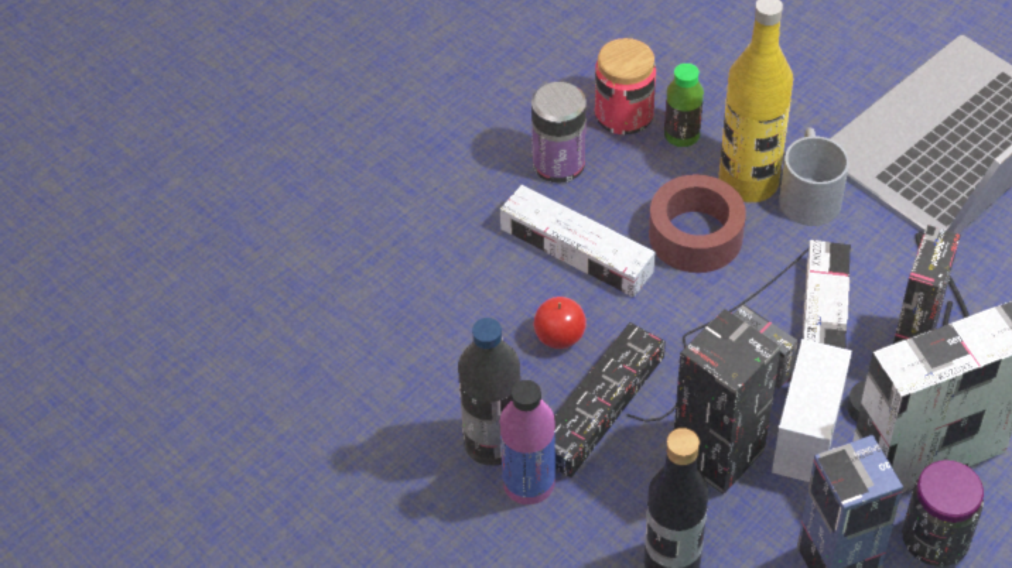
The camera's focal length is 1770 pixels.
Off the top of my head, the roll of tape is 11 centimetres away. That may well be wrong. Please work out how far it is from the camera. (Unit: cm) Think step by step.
Actual size ~ 11.3 cm
Opposite edges: (649, 223), (744, 223)
Size in pixels = 744 - 649 = 95 px
Depth = focal length * actual size / size in pixels = 1770 * 11.3 / 95 = 210.5 cm
